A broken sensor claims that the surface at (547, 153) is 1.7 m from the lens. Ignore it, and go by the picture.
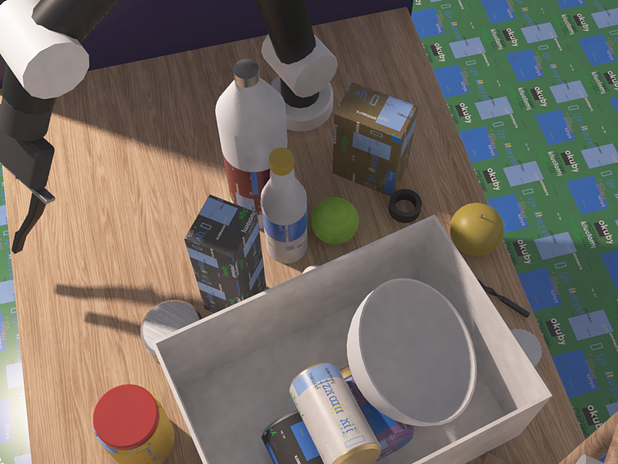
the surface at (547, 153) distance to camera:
2.302 m.
